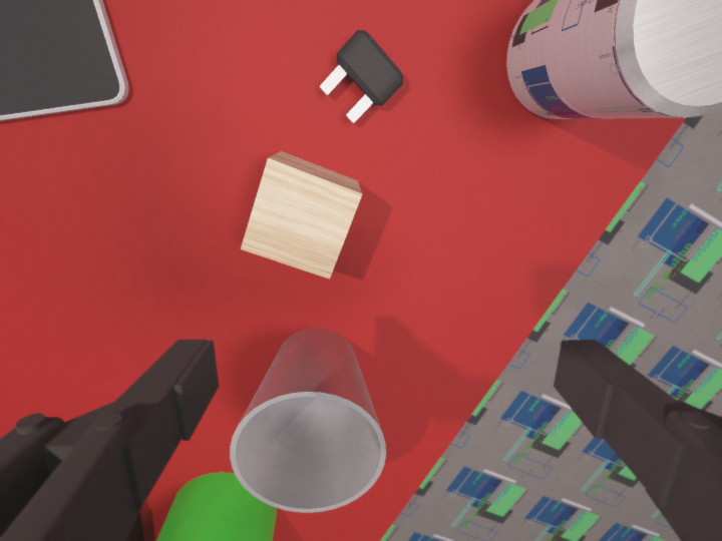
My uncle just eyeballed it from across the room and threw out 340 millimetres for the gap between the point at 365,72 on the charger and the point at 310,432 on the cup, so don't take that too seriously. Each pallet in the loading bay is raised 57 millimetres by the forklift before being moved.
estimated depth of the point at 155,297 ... 288 millimetres
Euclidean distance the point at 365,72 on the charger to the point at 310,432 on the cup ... 240 millimetres
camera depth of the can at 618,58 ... 152 millimetres
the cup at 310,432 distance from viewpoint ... 288 millimetres
